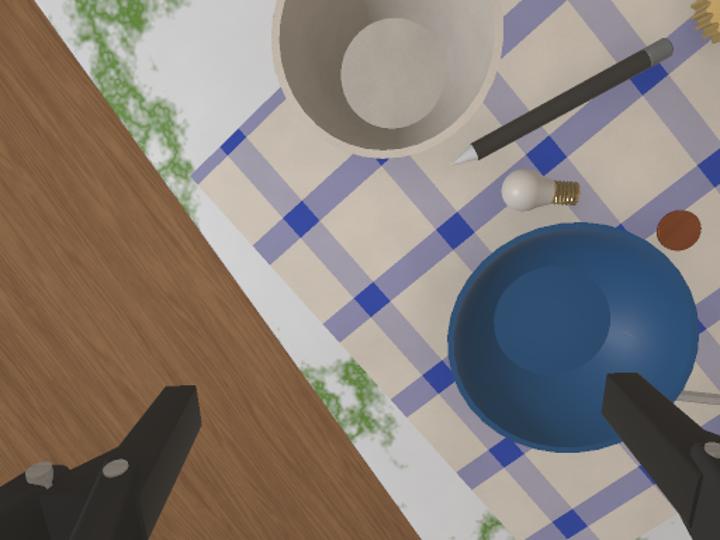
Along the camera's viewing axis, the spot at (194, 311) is 1100 mm out.
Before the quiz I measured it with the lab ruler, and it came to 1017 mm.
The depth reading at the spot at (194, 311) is 1017 mm.
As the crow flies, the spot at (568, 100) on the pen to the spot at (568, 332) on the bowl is 108 mm.
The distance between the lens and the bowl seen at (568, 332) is 251 mm.
